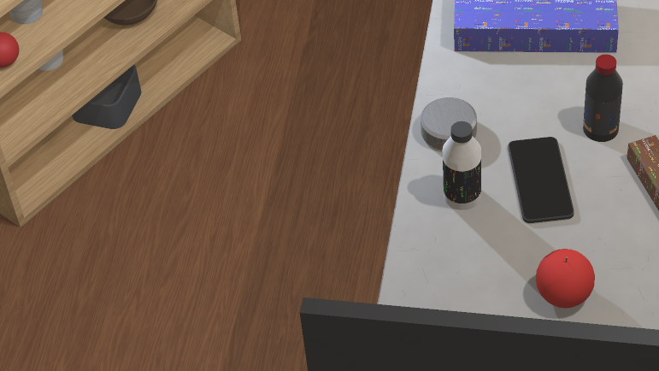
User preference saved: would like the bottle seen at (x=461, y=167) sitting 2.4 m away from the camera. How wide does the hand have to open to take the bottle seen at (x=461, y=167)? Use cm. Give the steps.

Depth ≈ 231.0 cm
Endpoints: (443, 165), (480, 165)
Size in pixels = 480 - 443 = 37 px
Focal length ≈ 1630 px
Actual size = depth · size in pixels / focal length = 231.0 · 37 / 1630 = 5.2 cm
